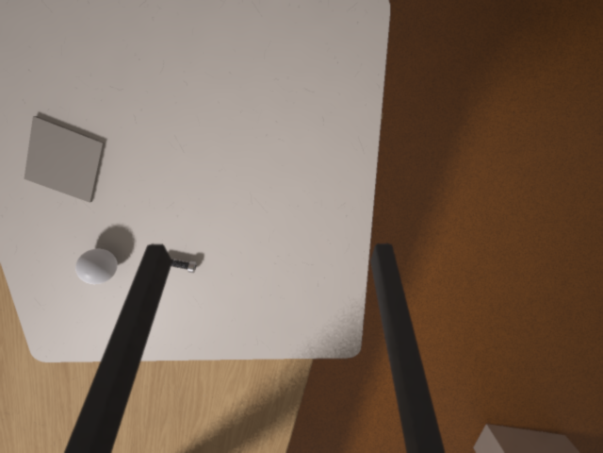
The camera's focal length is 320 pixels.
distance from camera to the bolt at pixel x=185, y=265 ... 0.318 metres
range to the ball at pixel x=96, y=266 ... 0.293 metres
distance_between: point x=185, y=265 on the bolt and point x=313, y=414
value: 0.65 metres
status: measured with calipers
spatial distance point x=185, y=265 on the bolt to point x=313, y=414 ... 0.65 metres
